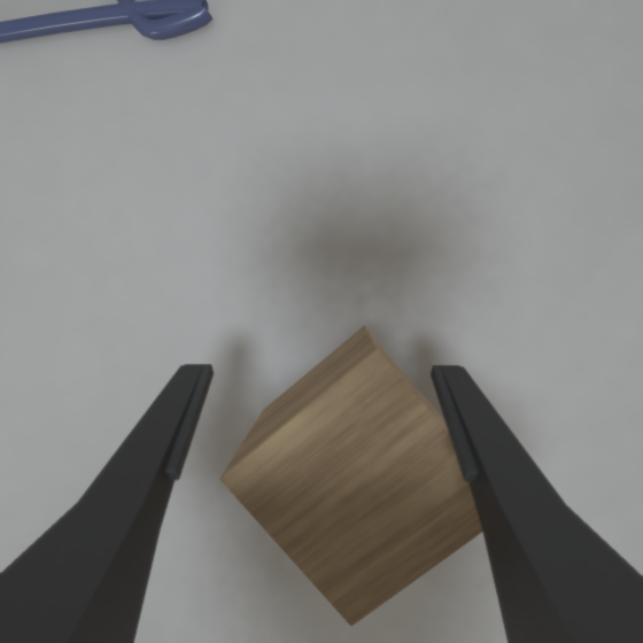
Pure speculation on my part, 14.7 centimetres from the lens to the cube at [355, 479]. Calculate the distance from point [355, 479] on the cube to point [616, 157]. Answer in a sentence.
The direct distance between point [355, 479] on the cube and point [616, 157] works out to 15.8 centimetres.

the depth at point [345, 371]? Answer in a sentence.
The camera sees point [345, 371] at a depth of 10.3 centimetres.

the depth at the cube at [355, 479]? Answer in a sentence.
The cube at [355, 479] has a depth from the camera of 10.1 centimetres.

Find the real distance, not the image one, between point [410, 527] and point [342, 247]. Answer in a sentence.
Measured in 3D, the distance from point [410, 527] to point [342, 247] is 10.4 centimetres.

